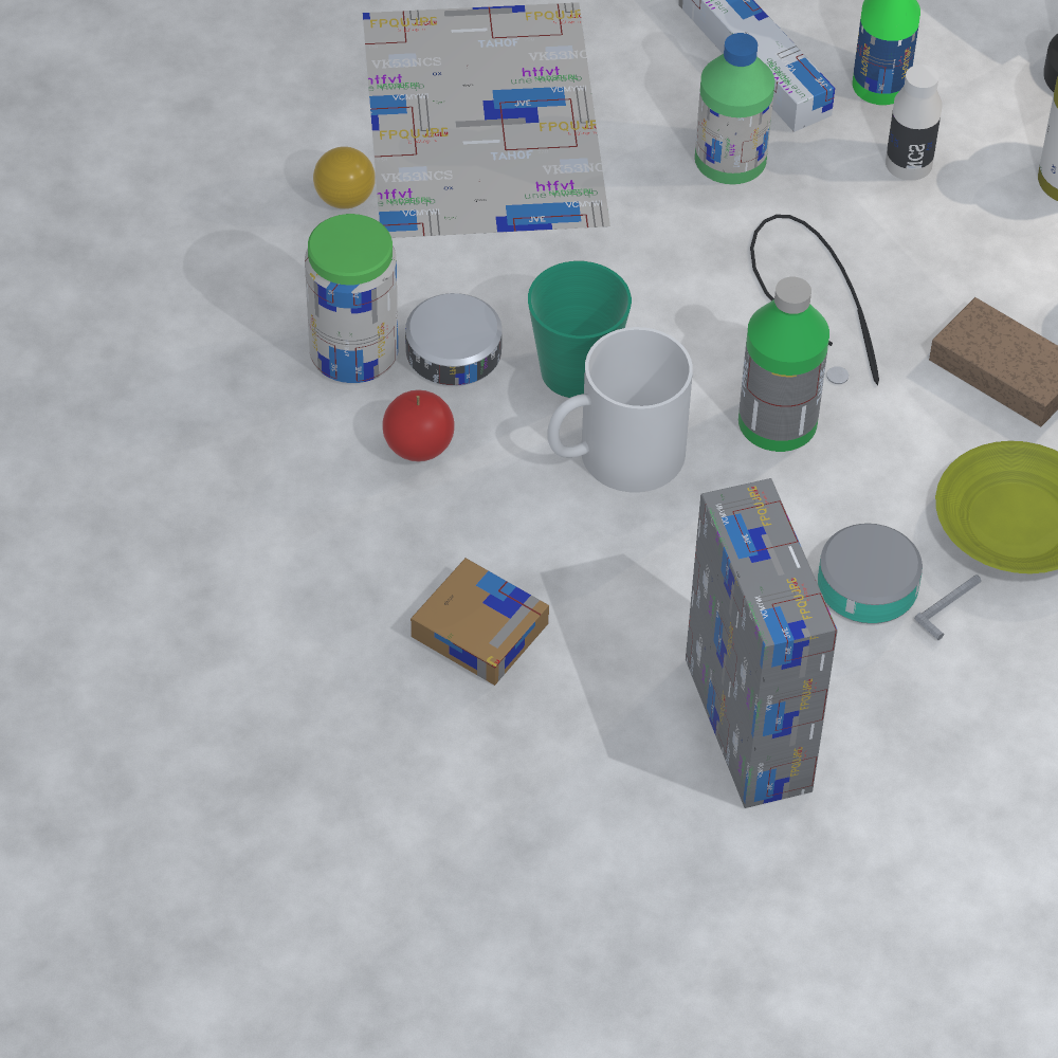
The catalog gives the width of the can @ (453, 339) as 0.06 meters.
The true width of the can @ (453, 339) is 0.06 meters.
